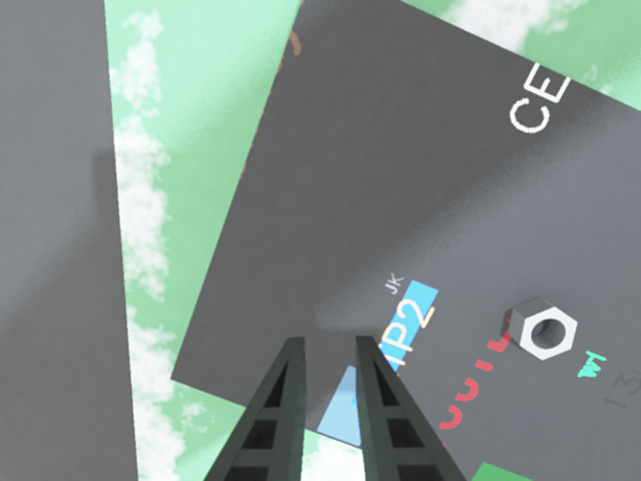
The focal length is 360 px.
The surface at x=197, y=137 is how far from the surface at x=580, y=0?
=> 13 centimeters
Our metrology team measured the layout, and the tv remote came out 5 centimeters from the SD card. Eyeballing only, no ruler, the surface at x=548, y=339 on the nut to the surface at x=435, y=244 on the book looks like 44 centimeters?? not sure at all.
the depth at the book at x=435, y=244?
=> 12 centimeters
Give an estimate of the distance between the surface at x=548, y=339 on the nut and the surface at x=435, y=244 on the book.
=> 5 centimeters
